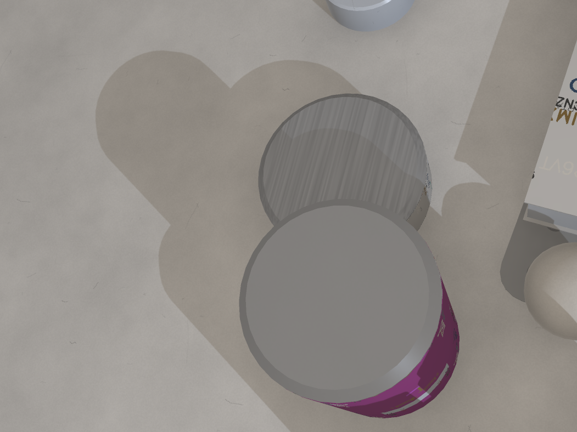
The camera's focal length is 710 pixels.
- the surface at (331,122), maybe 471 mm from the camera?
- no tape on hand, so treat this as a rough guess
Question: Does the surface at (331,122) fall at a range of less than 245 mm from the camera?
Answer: No

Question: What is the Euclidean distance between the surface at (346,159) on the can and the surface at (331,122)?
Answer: Approx. 22 mm

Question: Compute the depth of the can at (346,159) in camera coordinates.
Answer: Approx. 349 mm

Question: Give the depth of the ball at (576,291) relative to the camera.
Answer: Approx. 292 mm

